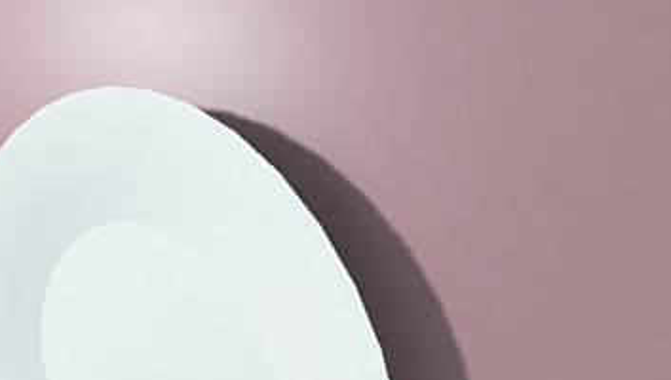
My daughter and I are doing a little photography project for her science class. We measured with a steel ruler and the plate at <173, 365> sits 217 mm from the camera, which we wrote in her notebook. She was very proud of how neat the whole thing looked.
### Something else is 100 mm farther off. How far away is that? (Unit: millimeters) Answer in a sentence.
Going by the figure you gave, it's 317 mm.

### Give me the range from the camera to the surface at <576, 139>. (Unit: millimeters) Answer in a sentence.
Seen from the camera, the surface at <576, 139> lies at a depth of 162 mm.

